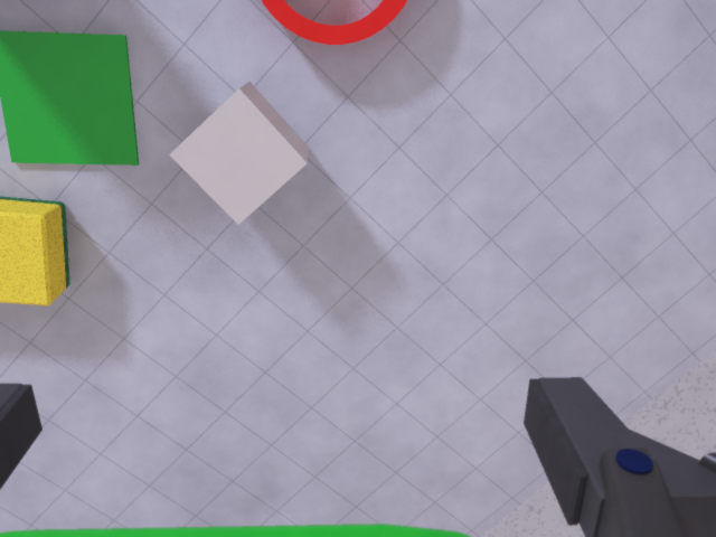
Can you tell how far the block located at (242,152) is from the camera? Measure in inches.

13.5

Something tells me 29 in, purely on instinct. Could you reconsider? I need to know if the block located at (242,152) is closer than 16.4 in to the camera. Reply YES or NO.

YES

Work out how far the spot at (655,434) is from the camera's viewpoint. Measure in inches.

60.2

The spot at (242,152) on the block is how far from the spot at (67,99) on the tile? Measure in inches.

4.9

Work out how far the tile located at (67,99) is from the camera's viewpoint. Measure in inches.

14.7

